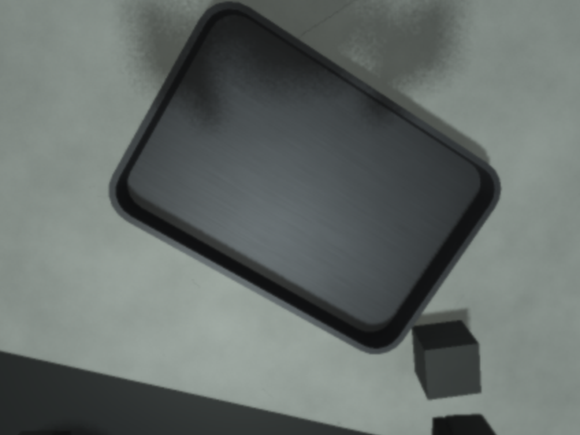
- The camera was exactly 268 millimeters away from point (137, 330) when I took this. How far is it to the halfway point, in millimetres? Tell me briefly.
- It works out to 134 millimeters.
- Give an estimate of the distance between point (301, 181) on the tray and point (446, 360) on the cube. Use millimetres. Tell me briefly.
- Straight line: 108 millimeters.
